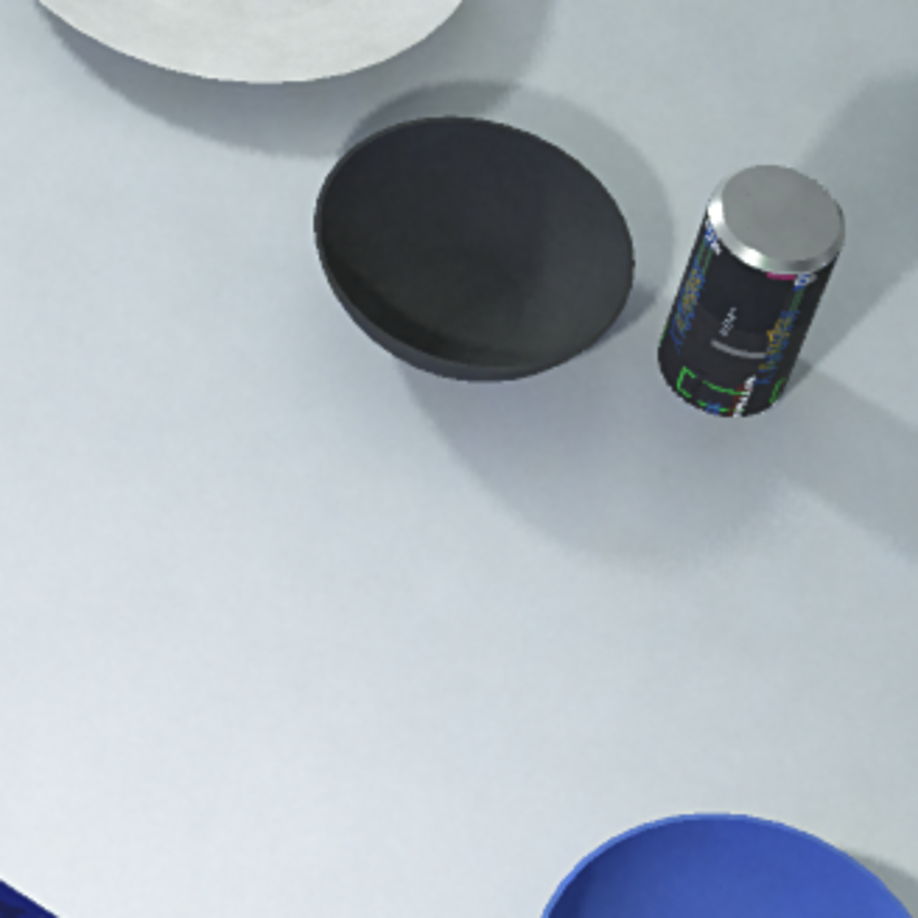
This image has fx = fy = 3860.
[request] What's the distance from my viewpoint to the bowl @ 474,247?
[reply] 1.91 m
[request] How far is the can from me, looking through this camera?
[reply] 1.81 m
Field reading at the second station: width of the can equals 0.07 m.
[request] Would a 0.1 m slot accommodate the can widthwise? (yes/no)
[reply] yes
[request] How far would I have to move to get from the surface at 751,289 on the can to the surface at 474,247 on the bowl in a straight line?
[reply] 0.19 m
